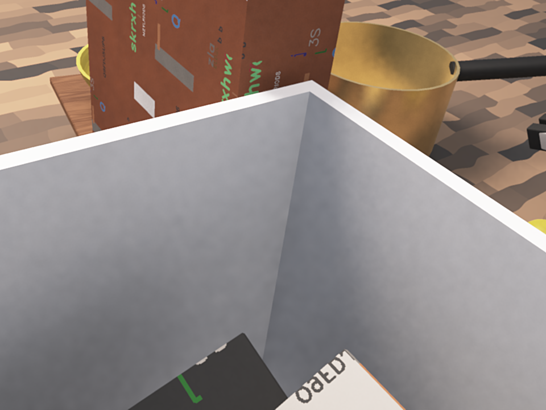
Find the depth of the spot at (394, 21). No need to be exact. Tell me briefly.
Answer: Maybe 41 in.
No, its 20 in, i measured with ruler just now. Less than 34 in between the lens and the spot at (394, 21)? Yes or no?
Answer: Yes.
